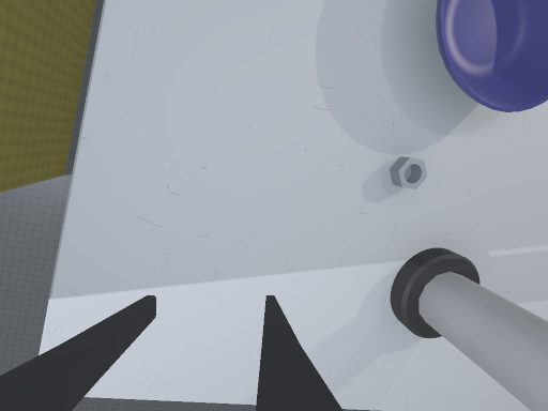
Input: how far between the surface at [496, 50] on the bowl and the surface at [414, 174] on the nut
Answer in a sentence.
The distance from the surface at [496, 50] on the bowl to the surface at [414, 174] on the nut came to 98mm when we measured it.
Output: The straight-line distance between the surface at [496, 50] on the bowl and the surface at [414, 174] on the nut is 98mm.
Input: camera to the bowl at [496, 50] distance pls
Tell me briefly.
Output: The depth of the bowl at [496, 50] is 199mm.
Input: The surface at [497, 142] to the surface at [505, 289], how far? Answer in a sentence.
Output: A string stretched from the surface at [497, 142] to the surface at [505, 289] would measure 128mm.
